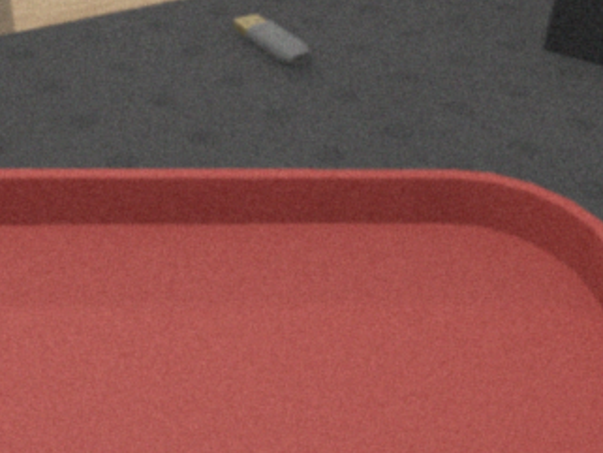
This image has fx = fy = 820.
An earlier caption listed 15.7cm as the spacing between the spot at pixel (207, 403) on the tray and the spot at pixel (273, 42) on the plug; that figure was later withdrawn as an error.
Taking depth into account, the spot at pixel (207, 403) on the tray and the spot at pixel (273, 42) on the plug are 18.6cm apart.
